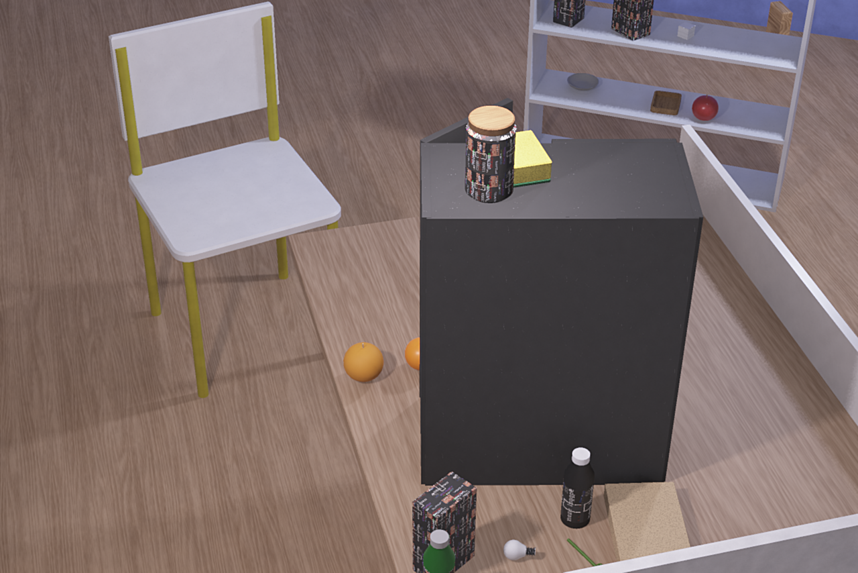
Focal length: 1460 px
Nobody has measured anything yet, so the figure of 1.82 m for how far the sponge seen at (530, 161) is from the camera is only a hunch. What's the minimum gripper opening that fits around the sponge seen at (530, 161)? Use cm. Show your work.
Depth ~ 237.5 cm
Edges: (514, 158), (550, 160)
Span in pixels = sqrt((550 - 514)**2 + (160 - 158)**2) = 36 px
Actual span = depth * span in pixels / focal length = 237.5 * 36 / 1460 = 5.9 cm
